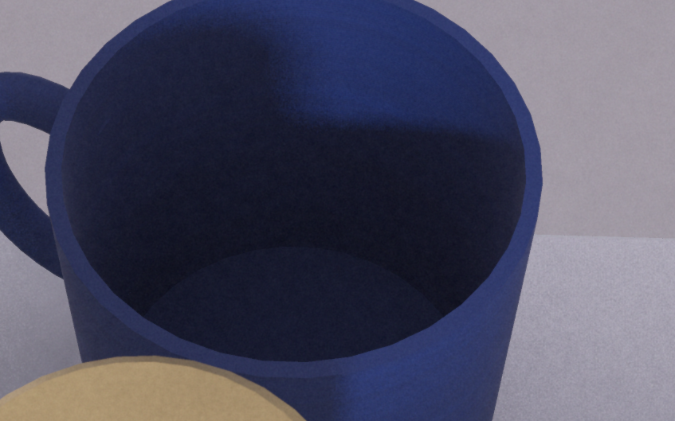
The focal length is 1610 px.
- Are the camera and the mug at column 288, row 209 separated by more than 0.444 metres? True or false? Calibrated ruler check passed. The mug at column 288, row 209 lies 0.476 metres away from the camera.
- True
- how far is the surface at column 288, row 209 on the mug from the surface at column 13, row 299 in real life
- Roughly 0.089 metres
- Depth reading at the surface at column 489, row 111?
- Roughly 0.389 metres
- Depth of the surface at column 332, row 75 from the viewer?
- Roughly 0.422 metres
